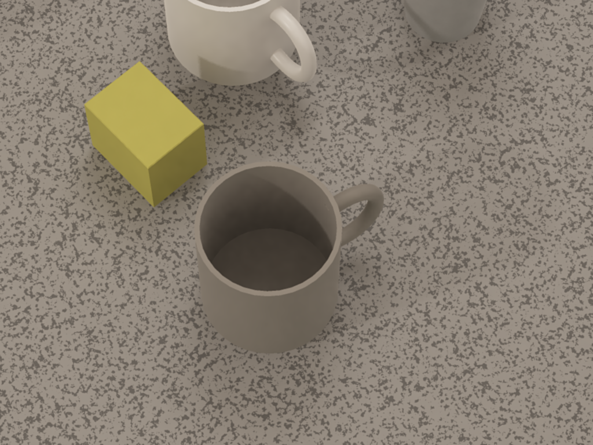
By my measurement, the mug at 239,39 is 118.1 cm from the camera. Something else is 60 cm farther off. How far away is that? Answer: 178.1 cm
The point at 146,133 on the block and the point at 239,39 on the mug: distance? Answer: 8.6 cm
